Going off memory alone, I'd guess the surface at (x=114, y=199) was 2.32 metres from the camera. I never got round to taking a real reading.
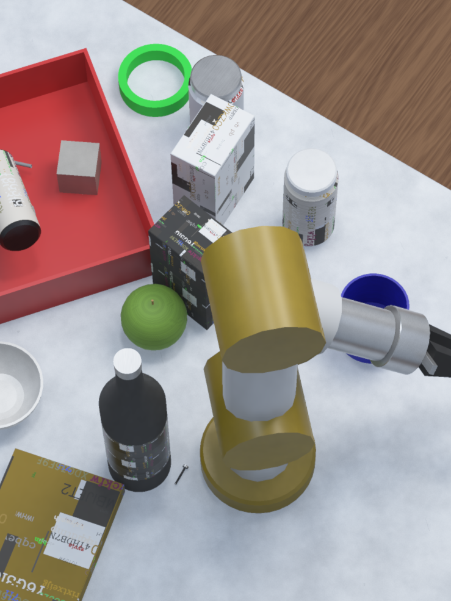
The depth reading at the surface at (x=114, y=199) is 2.7 metres.
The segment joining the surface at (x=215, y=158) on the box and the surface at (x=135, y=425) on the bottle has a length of 0.37 metres.
